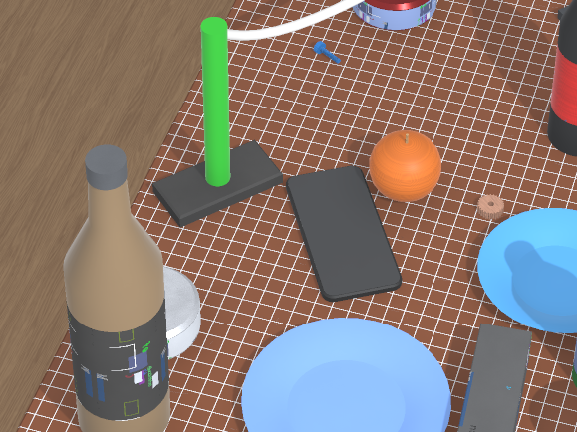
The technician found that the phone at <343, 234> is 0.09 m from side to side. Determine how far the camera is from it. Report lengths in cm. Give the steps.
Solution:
True span ~ 9.0 cm (given)
Edges: (305, 246), (380, 221)
Span in the image = sqrt((380 - 305)**2 + (246 - 221)**2) = 79 px
Focal length ~ 2240 px
Depth = focal length * true span / span in the image = 2240 * 9.0 / 79 = 255.2 cm
